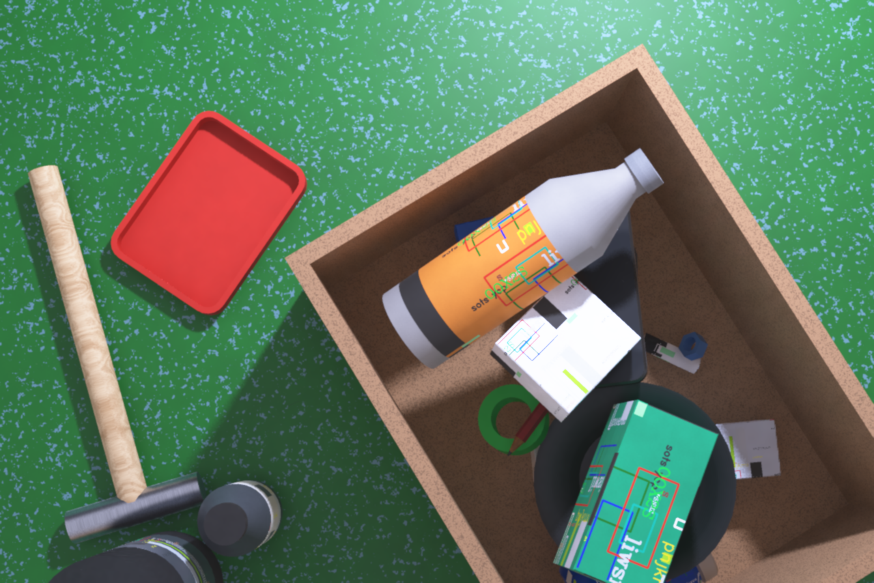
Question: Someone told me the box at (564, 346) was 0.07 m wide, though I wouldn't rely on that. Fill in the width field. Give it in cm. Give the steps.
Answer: Depth ≈ 96.6 cm
Edges: (524, 386), (604, 303)
Span in pixels = √((604 - 524)² + (386 - 303)²) = 115 px
Focal length ≈ 1340 px
True span = depth · span in pixels / focal length = 96.6 · 115 / 1340 = 8.3 cm
